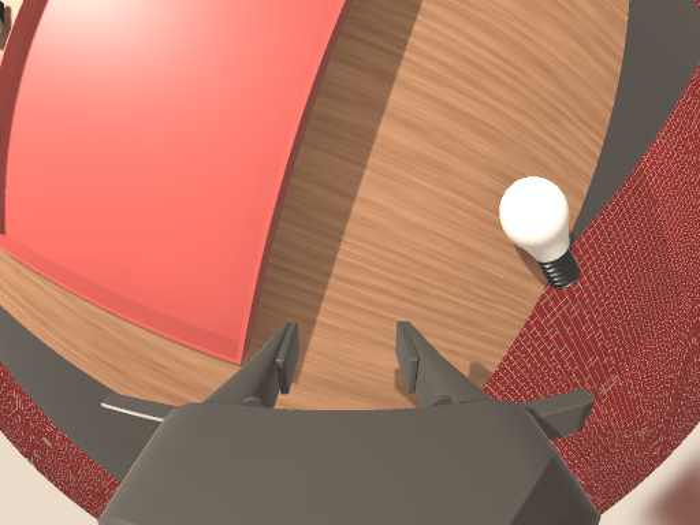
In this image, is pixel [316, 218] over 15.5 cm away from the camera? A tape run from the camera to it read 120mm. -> no
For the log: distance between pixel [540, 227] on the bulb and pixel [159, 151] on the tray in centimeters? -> roughly 15.1 cm
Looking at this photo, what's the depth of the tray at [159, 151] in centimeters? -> roughly 10.7 cm
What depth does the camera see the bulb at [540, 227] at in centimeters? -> roughly 9.4 cm
